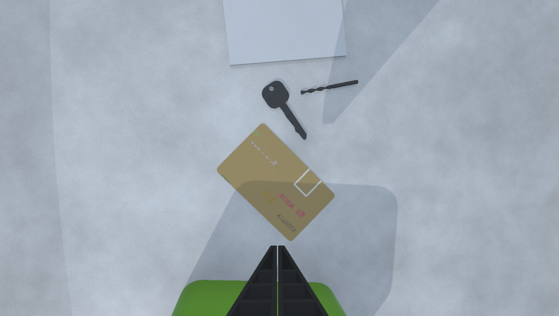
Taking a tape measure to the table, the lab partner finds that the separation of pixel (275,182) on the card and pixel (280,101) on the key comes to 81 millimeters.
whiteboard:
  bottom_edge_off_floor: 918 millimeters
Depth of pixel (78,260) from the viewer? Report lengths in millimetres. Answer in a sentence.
In camera coordinates, pixel (78,260) has a depth of 309 millimeters.
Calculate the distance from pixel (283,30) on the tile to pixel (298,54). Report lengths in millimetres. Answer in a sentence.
The segment joining pixel (283,30) on the tile and pixel (298,54) has a length of 28 millimeters.
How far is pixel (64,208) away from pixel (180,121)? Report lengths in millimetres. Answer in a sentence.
Going straight from pixel (64,208) to pixel (180,121) covers 136 millimeters.
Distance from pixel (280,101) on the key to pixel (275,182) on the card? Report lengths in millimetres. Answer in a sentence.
The straight-line distance between pixel (275,182) on the card and pixel (280,101) on the key is 81 millimeters.
